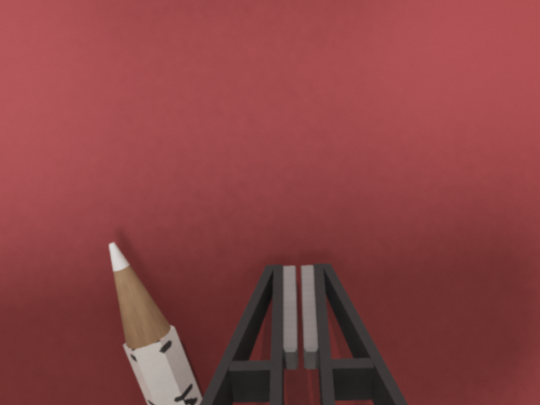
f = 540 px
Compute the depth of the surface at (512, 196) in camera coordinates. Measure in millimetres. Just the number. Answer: 106
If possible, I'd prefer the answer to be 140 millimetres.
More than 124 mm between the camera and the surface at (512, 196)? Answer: no
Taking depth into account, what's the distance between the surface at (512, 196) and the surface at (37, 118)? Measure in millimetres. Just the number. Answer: 90
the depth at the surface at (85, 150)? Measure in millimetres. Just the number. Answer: 95
